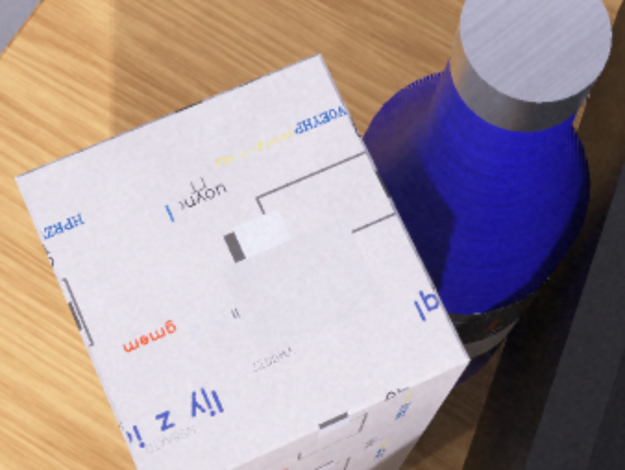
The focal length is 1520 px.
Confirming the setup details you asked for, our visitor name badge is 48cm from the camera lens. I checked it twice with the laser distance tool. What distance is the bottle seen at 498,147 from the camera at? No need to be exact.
about 32cm
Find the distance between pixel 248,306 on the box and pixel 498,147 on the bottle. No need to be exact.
about 6cm
